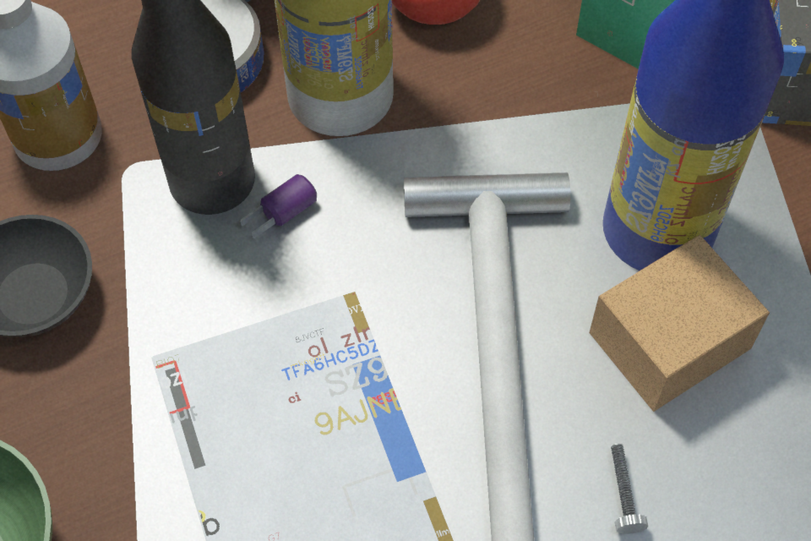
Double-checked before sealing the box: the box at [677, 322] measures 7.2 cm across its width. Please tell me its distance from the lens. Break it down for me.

Physical size = 7.2 cm (from the question)
Edges: (613, 362), (740, 280)
Apparent size = sqrt((740 - 613)^2 + (362 - 280)^2) = 151 px
Focal length: about 1310 px
Depth = focal length * physical size / apparent size = 1310 * 7.2 / 151 = 62.5 cm
